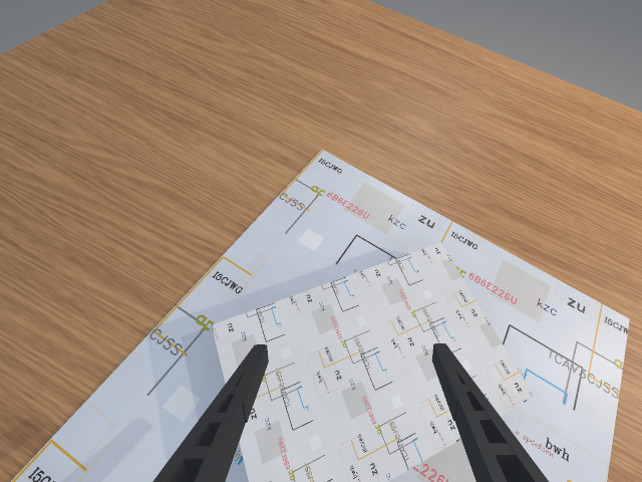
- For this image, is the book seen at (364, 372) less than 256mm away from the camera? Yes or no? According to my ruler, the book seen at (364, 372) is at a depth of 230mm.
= Yes.
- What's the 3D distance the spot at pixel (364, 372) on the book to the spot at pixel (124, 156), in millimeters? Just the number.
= 318
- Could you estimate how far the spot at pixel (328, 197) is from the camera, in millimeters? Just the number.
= 334
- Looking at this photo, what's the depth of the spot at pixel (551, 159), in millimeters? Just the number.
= 374
